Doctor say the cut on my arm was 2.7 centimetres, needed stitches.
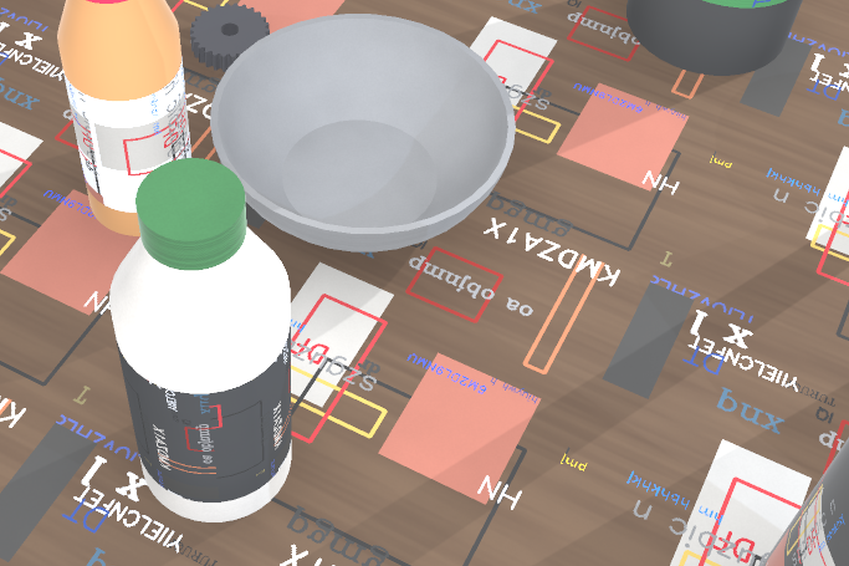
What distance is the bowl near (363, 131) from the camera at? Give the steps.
Real size ~ 12.0 cm
Edges: (211, 133), (513, 133)
Apparent size = 513 - 211 = 302 px
Focal length ~ 1280 px
Distance from the camera = focal length * real size / apparent size = 1280 * 12.0 / 302 = 50.9 cm
